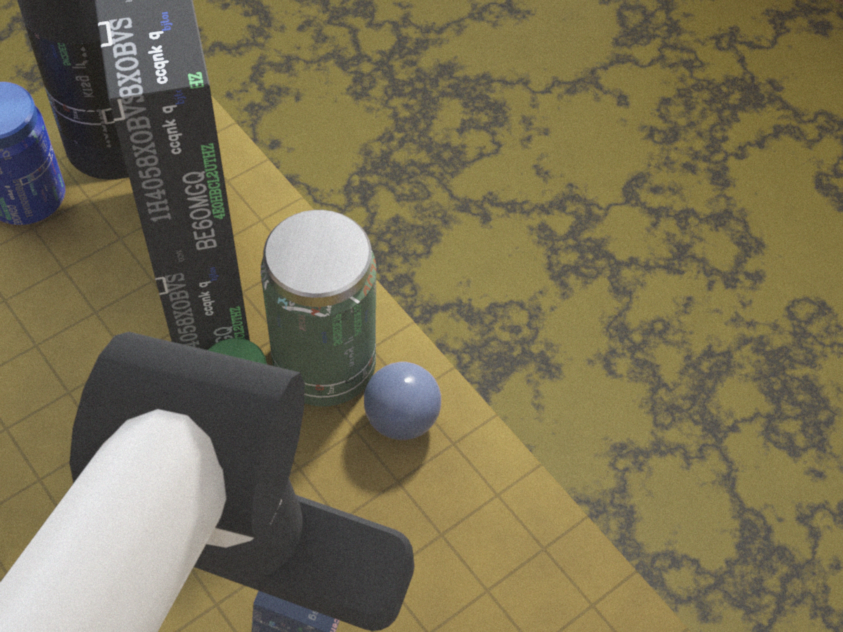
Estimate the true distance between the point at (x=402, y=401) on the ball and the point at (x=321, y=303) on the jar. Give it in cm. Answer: Estimated: 10.4 centimeters.
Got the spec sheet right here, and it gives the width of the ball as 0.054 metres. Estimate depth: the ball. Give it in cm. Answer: It's 85.4 centimeters away.
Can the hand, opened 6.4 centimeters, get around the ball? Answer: Yes.
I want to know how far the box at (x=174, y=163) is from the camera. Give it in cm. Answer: It's 71.7 centimeters away.
